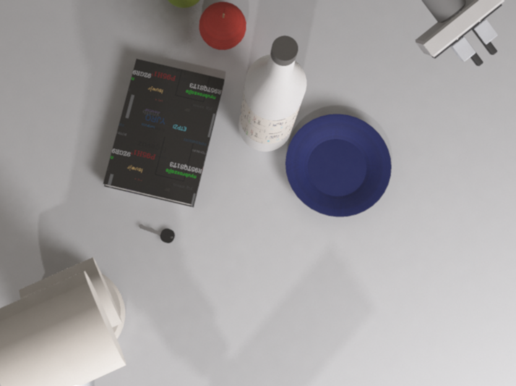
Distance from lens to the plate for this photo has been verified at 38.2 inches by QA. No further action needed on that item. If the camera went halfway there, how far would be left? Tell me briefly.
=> Going by the figure you gave, it's 19.1 inches.
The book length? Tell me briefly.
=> 5.5 inches.
